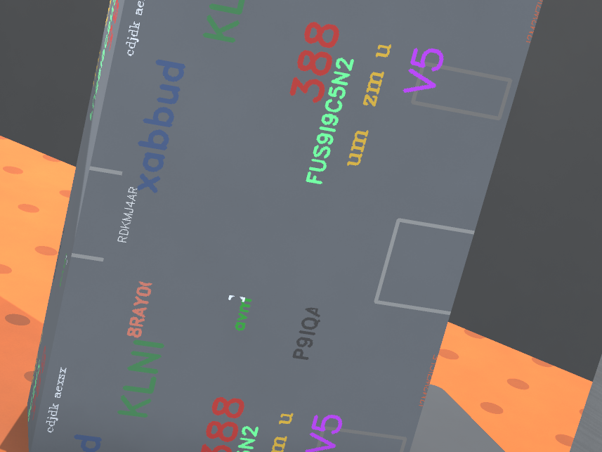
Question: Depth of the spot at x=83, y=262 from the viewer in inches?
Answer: Relative to the camera, the spot at x=83, y=262 sits at a depth of 30.7 inches.

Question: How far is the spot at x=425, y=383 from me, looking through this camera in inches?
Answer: Relative to the camera, the spot at x=425, y=383 sits at a depth of 32.9 inches.

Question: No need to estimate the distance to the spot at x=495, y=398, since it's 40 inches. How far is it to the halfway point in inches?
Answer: That would be 20 inches.

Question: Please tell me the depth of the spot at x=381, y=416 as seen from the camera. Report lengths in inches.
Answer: In camera coordinates, the spot at x=381, y=416 has a depth of 33 inches.

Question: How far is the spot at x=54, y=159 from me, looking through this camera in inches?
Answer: The depth of the spot at x=54, y=159 is 48.2 inches.

